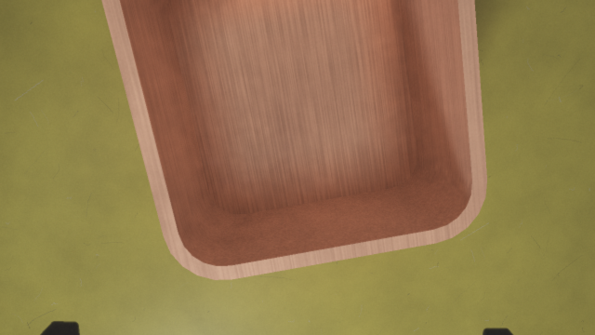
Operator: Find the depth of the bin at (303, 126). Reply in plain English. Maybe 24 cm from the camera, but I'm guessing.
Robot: The camera is 28.2 cm from the bin at (303, 126).
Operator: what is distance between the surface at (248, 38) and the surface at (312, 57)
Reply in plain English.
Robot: 4.6 cm
